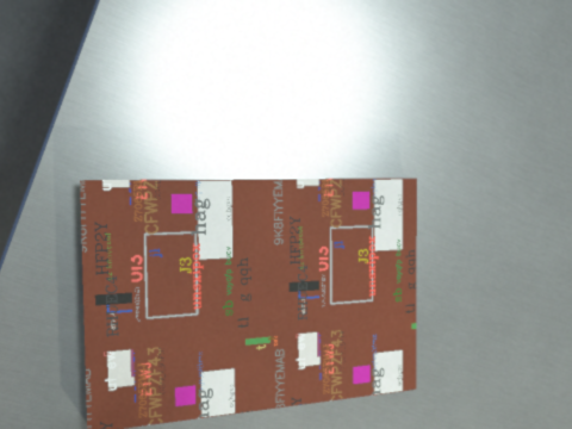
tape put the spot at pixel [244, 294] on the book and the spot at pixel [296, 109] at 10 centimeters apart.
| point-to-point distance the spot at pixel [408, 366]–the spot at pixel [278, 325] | 8 centimeters |
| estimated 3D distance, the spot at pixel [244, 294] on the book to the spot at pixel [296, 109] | 10 centimeters |
